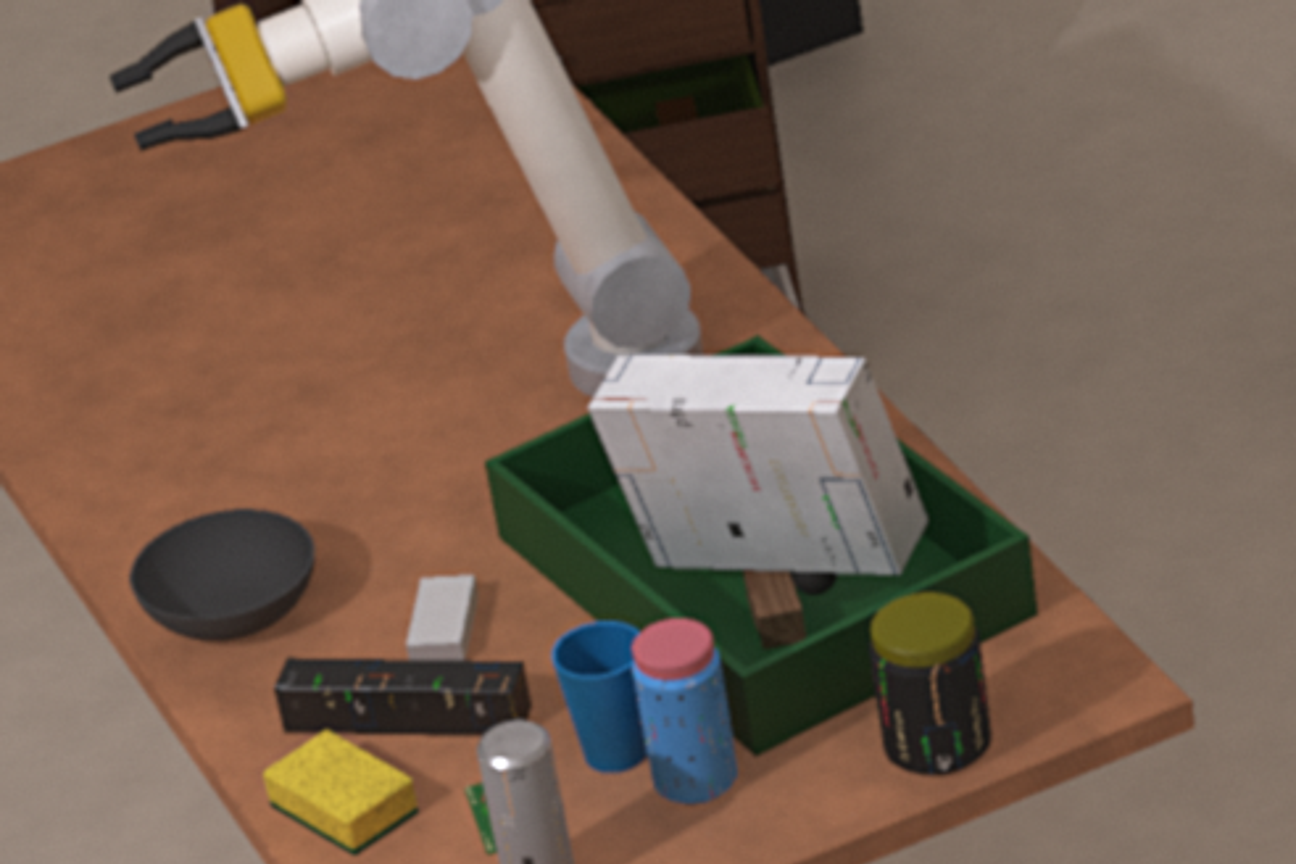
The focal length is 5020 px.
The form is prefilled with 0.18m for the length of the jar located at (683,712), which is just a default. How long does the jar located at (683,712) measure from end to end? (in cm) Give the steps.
Distance from the camera: about 367.6 cm
Edge pixels: (668, 620), (699, 802)
Apparent size = sqrt((699 - 668)^2 + (802 - 620)^2) = 185 px
Real size = distance from the camera * apparent size / focal length = 367.6 * 185 / 5020 = 13.5 cm
